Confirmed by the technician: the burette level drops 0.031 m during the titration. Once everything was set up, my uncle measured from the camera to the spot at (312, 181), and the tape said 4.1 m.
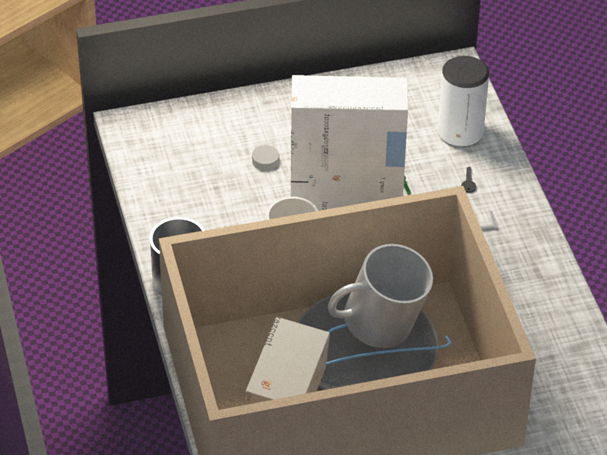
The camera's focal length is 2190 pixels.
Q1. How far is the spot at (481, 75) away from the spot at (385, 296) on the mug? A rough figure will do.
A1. about 0.5 m

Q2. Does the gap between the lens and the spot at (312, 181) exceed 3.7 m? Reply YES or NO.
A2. YES

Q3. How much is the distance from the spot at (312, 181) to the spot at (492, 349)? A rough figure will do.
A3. about 0.5 m

